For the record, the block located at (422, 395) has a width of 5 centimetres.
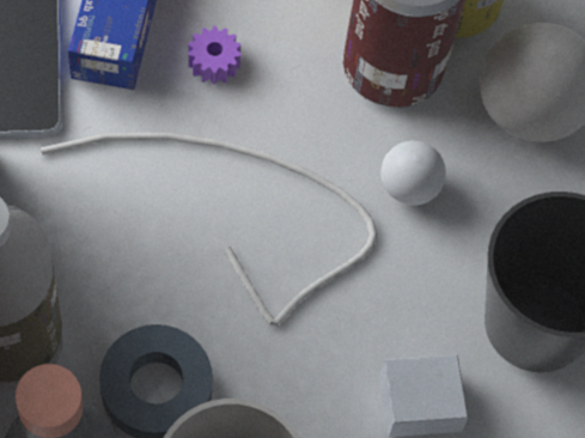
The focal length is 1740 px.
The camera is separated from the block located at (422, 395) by 109 centimetres.
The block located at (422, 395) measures 5 centimetres across.
